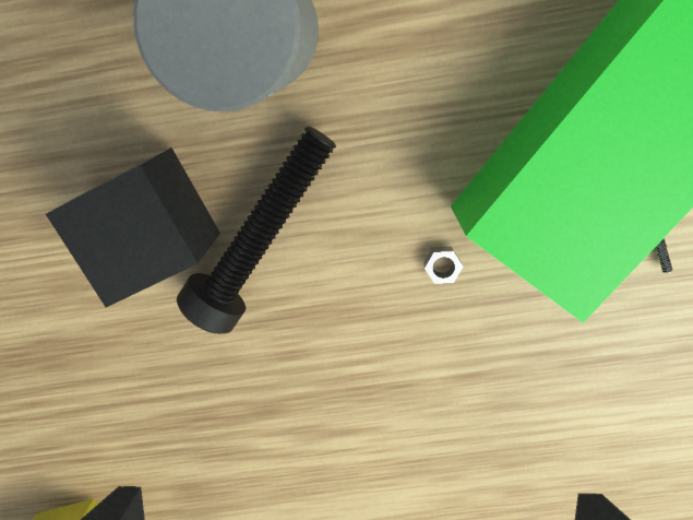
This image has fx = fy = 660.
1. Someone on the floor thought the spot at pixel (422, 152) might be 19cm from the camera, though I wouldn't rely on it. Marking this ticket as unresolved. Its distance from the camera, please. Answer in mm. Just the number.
186
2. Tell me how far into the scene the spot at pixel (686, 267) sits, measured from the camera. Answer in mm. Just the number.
195
